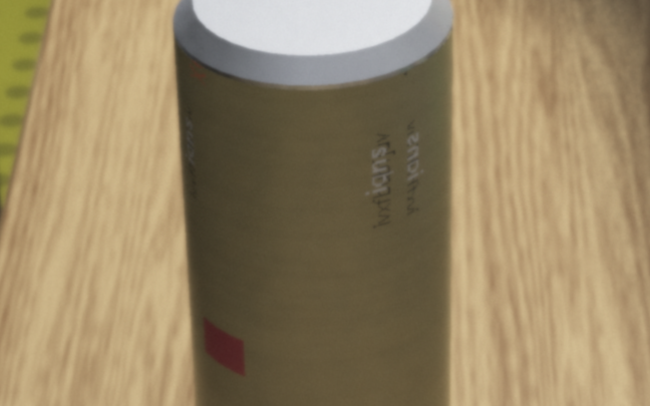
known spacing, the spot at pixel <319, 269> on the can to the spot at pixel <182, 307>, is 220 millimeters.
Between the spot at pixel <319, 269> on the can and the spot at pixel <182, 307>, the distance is 220 millimeters.
